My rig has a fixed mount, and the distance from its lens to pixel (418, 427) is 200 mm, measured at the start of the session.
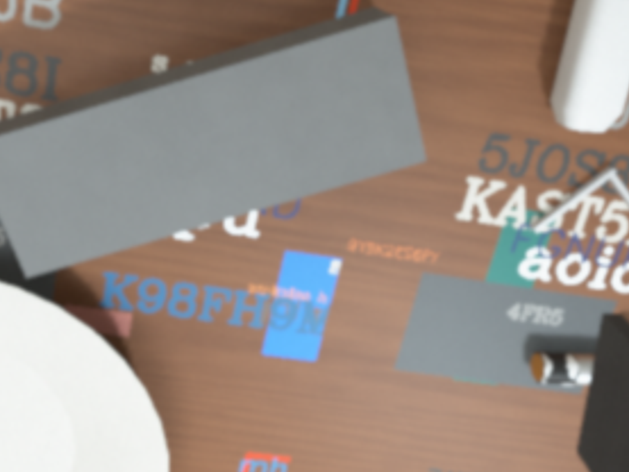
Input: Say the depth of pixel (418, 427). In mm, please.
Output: 200 mm.
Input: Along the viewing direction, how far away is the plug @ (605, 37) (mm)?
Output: 151 mm.
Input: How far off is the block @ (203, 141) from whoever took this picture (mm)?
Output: 140 mm.
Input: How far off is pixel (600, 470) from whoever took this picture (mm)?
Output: 70 mm.
